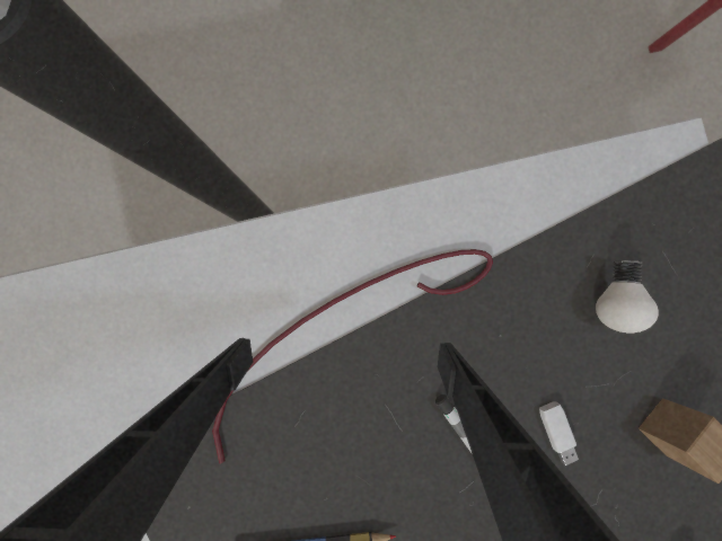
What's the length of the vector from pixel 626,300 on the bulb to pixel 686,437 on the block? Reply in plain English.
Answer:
approx 110 millimeters
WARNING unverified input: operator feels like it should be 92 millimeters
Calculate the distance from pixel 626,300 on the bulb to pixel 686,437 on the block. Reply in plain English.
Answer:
Roughly 110 millimeters in a straight line.
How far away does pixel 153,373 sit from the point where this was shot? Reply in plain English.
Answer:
207 millimeters, roughly.
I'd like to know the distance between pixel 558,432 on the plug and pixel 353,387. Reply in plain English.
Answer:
The distance is about 167 millimeters.
